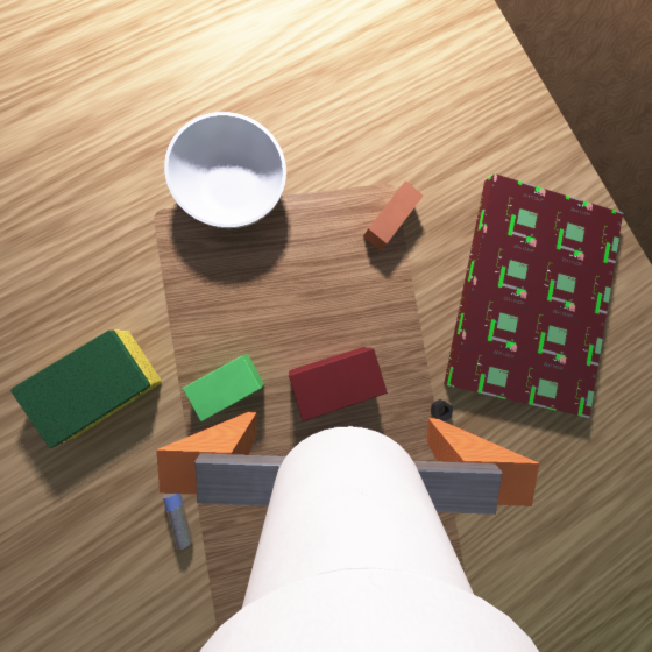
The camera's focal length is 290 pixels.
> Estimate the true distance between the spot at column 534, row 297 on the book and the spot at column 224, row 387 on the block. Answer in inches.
13.3
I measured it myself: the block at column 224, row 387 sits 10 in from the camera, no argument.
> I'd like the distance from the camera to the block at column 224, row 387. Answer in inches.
10
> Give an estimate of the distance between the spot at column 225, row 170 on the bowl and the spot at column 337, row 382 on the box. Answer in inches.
9.2
